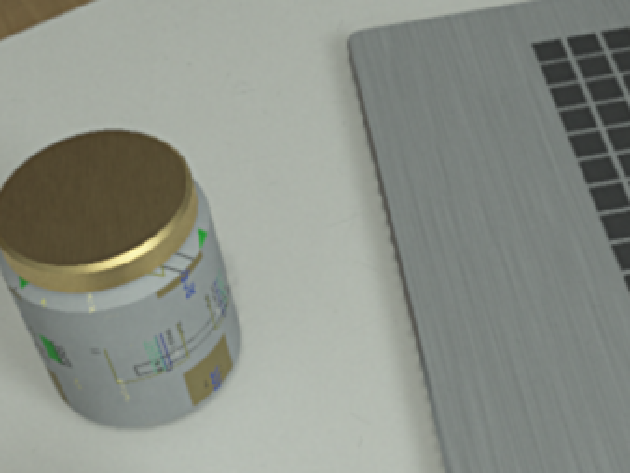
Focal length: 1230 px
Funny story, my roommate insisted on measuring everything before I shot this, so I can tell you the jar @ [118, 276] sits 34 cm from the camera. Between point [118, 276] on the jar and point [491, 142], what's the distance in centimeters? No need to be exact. The straight-line distance between point [118, 276] on the jar and point [491, 142] is 17 cm.
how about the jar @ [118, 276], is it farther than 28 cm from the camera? Yes
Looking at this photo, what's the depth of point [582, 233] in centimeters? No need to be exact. Measured from the camera, point [582, 233] is 41 cm away.
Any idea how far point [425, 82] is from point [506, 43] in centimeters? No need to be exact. From point [425, 82] to point [506, 43] it is 4 cm.
